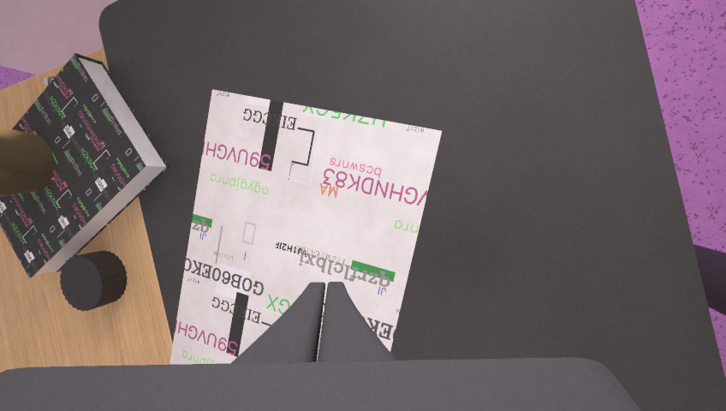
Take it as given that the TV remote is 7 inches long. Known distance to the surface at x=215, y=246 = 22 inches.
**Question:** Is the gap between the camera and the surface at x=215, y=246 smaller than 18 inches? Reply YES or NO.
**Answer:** NO

